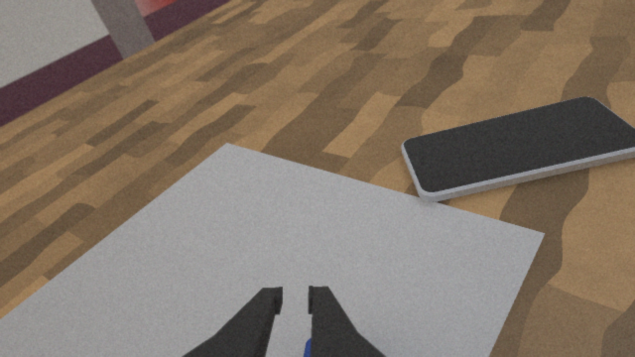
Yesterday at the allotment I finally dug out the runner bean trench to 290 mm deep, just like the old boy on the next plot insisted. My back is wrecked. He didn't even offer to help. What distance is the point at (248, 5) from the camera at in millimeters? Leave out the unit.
814
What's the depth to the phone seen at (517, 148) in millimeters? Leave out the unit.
274
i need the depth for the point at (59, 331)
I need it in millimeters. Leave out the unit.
260
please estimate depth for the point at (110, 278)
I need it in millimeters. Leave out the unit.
288
